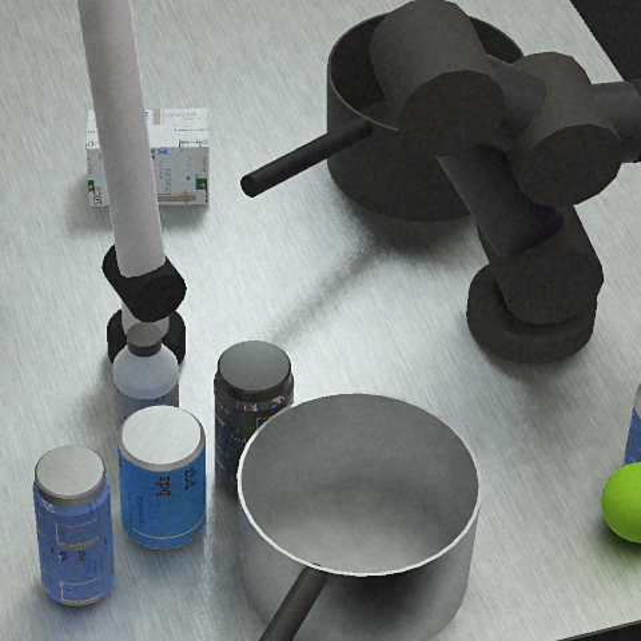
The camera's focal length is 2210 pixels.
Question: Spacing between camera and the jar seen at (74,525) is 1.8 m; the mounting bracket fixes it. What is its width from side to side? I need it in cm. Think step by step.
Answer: Distance ≈ 180.0 cm (from the question)
Opposite edges: (36, 527), (111, 523)
Size in pixels = √((111 - 36)² + (527 - 523)²) = 75 px
True size = distance × size in pixels / focal length = 180.0 × 75 / 2210 = 6.1 cm
